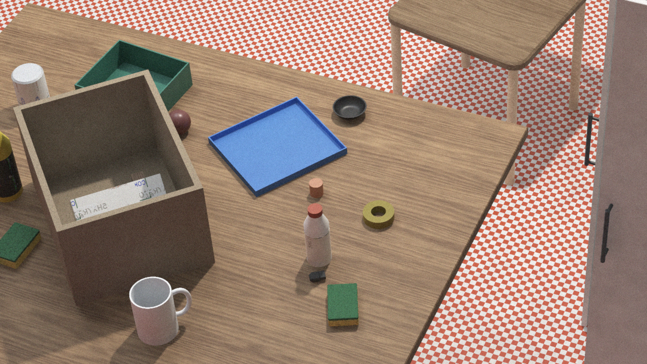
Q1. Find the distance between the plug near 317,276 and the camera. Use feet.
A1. About 10.4 ft.

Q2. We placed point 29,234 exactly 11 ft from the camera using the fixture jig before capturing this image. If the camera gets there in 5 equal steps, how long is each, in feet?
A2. 2.2 ft.

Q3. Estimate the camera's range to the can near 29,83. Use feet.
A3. About 11.8 ft.

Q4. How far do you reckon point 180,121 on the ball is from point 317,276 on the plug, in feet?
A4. About 1.8 ft.

